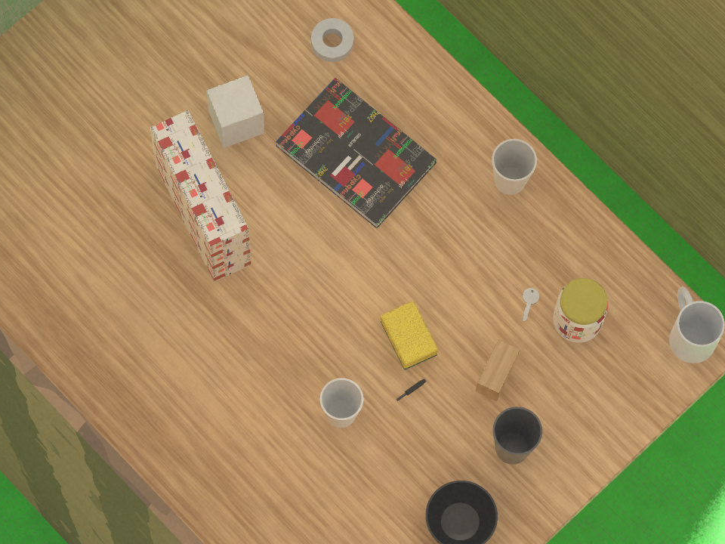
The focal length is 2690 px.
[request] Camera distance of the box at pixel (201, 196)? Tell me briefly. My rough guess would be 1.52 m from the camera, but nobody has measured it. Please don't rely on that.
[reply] 4.01 m, roughly.
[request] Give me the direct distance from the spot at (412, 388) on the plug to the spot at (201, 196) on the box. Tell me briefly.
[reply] Roughly 0.44 m in a straight line.
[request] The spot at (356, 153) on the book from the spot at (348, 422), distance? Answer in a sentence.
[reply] They're about 0.44 m apart.
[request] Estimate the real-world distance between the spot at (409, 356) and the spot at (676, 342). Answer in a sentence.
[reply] The distance is about 0.4 m.
